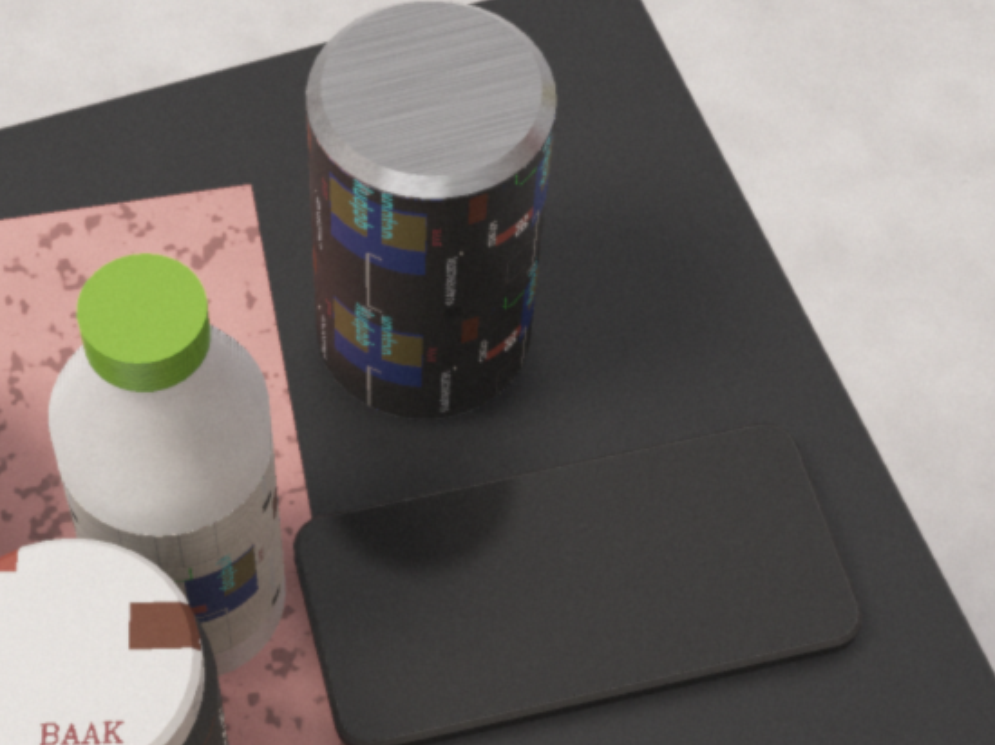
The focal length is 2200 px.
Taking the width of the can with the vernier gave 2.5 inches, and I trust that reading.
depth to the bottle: 20.8 inches
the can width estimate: 2.5 inches
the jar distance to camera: 20.5 inches
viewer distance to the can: 22.5 inches
